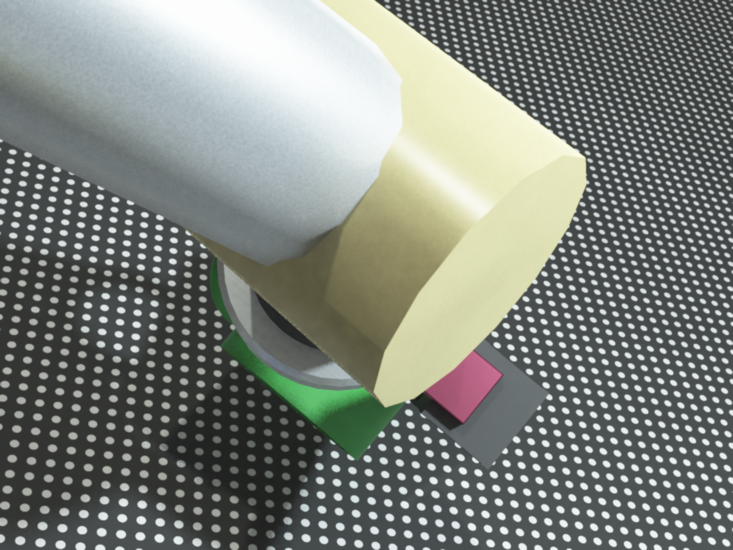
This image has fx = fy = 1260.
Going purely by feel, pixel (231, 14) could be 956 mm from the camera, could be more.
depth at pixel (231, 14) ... 204 mm
